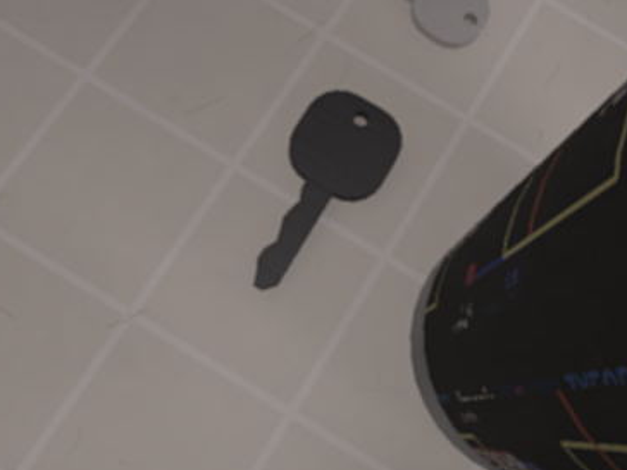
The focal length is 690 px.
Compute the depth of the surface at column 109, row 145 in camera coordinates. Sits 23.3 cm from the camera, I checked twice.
23.3 cm
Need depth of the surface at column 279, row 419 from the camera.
about 21.3 cm
